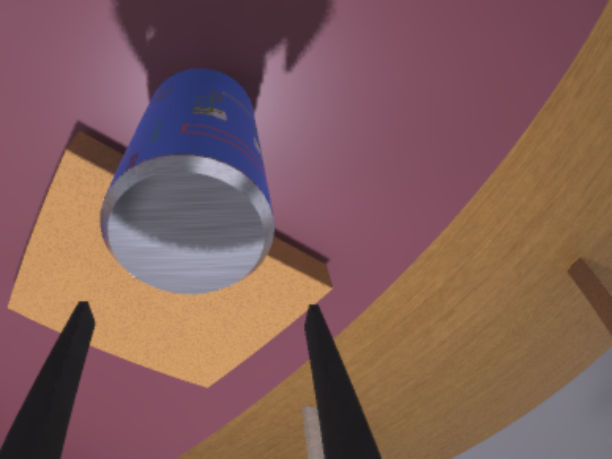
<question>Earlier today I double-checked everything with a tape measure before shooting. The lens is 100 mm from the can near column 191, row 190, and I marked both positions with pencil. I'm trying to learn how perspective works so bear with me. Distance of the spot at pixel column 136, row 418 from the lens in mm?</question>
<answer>384</answer>
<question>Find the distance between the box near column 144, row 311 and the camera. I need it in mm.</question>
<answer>235</answer>
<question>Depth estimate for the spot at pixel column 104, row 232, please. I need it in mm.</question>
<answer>105</answer>
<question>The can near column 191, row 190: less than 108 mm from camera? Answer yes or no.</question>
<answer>Yes</answer>
